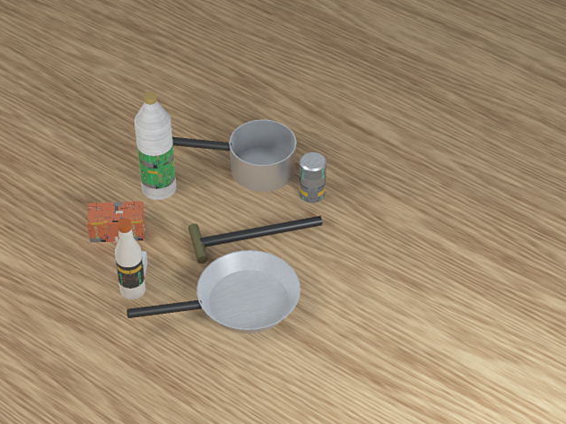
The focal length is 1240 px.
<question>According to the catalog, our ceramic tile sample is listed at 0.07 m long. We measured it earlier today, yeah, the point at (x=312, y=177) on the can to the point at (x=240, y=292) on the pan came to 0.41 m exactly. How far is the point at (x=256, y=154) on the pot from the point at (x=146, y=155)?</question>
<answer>0.4 m</answer>
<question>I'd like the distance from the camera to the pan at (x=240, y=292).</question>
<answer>3.42 m</answer>
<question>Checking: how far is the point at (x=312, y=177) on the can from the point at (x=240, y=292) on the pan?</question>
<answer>0.41 m</answer>
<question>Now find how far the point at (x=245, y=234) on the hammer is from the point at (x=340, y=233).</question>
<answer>0.28 m</answer>
